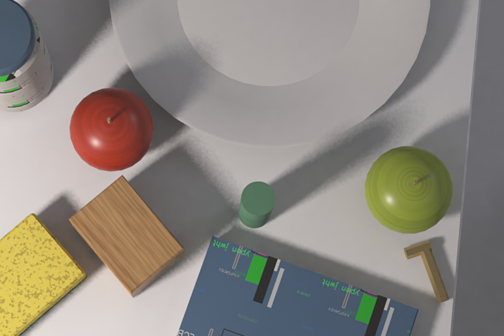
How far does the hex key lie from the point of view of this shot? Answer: Approx. 114.7 cm
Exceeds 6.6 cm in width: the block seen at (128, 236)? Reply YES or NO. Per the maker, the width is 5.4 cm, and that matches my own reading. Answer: NO
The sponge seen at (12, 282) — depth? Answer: Approx. 113.1 cm
